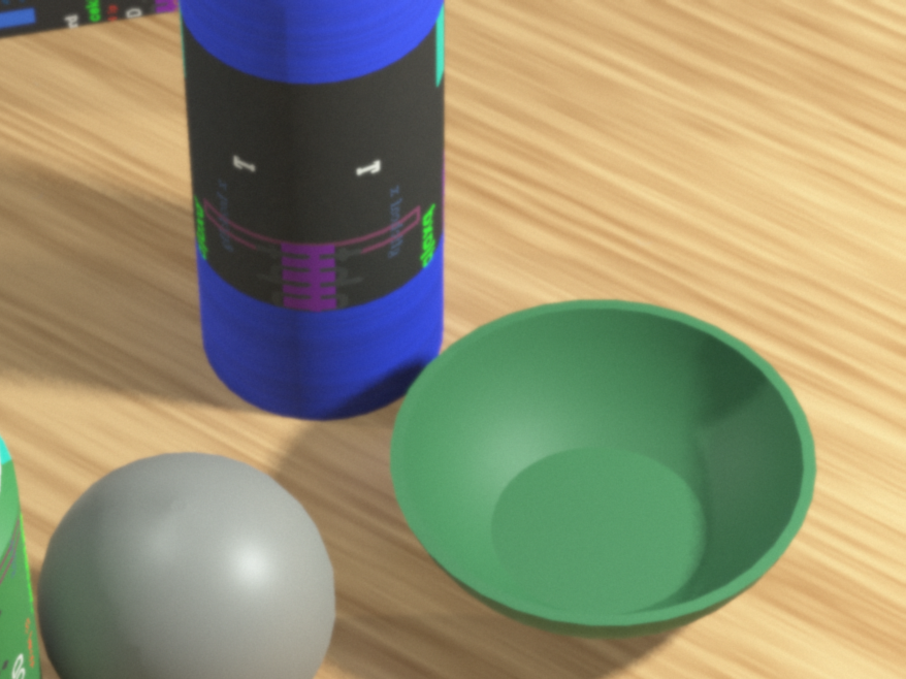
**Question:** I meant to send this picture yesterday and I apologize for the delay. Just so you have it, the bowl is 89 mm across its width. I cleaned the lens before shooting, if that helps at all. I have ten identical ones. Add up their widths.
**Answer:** 890 mm

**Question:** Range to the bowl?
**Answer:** 856 mm

